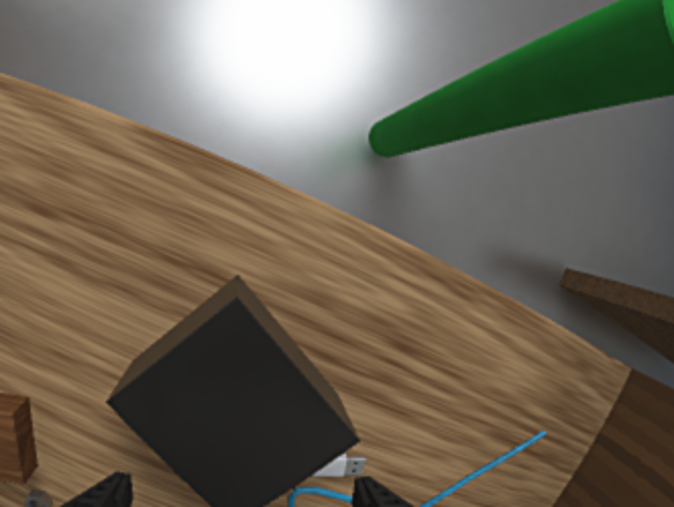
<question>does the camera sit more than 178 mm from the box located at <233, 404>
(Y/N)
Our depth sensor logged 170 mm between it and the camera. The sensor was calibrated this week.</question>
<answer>N</answer>
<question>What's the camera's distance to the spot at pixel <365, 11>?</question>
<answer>Approximately 959 mm</answer>
